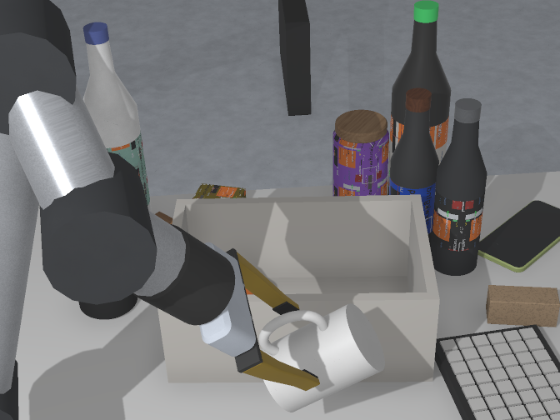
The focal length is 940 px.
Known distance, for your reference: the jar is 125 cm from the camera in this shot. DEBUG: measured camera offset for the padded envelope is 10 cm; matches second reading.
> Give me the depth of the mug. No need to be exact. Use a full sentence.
In camera coordinates, the mug has a depth of 90 cm.
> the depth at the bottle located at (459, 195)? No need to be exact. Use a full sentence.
The bottle located at (459, 195) has a depth from the camera of 113 cm.
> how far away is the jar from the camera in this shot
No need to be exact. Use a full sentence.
The z-distance from the camera to the jar is 125 cm.
